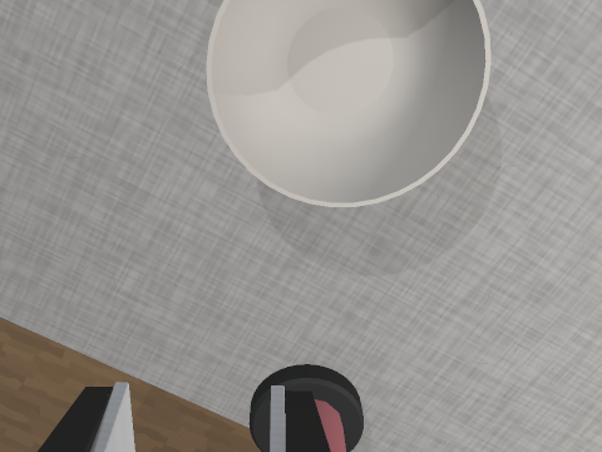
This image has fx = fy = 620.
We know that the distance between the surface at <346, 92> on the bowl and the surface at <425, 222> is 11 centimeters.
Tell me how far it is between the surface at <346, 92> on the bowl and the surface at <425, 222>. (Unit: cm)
11
